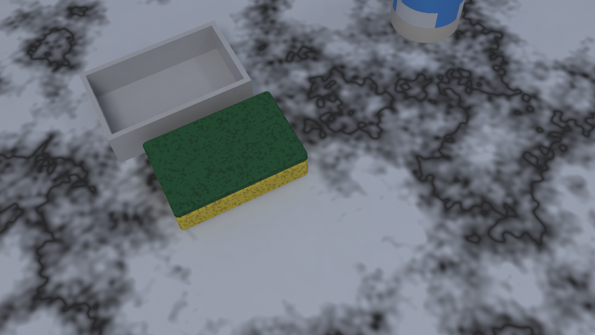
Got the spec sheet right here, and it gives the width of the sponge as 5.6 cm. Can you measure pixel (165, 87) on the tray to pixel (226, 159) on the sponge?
Going straight from pixel (165, 87) on the tray to pixel (226, 159) on the sponge covers 8.4 cm.
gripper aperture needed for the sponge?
Width-wise, the sponge comes in at 5.6 cm.
